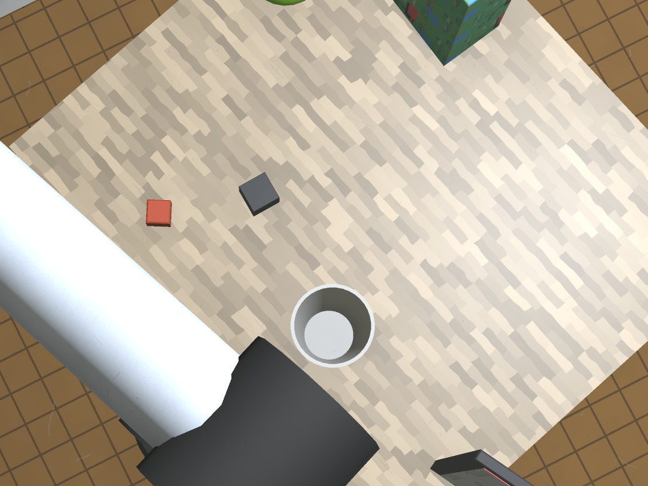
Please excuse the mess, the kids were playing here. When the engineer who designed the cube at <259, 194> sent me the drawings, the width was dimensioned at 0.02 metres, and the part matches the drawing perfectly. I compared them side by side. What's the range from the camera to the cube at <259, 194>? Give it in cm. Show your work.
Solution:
Physical size = 2.0 cm (from the question)
Edges: (245, 202), (272, 186)
Size in pixels = √((272 - 245)² + (202 - 186)²) = 31 px
Focal length ≈ 1880 px
Depth = focal length × physical size / size in pixels = 1880 × 2.0 / 31 = 121.3 cm
